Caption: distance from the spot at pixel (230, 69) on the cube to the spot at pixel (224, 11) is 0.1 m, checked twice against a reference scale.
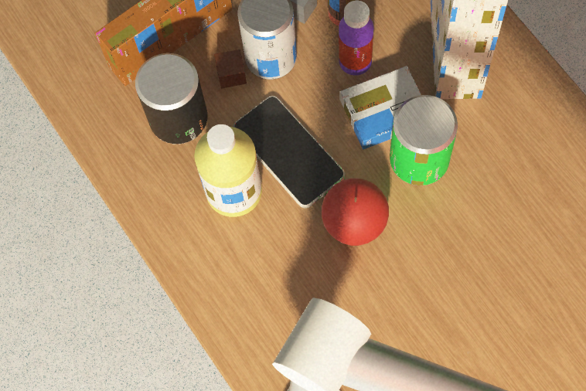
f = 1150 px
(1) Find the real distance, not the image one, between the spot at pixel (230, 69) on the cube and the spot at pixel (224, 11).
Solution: 0.1 m
